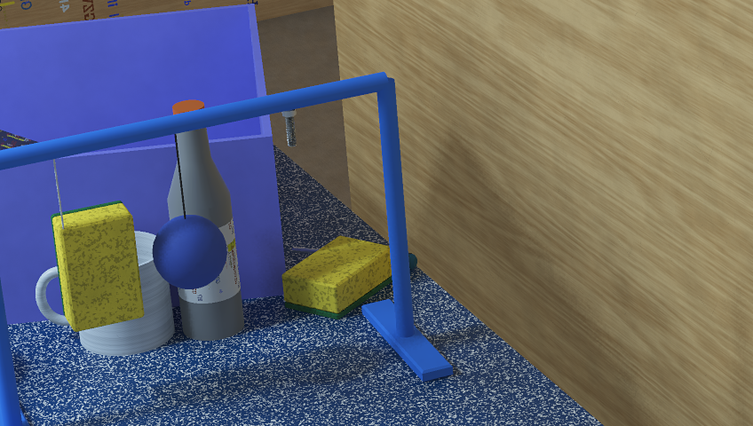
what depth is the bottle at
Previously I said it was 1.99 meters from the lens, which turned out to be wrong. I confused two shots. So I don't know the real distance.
2.37 meters
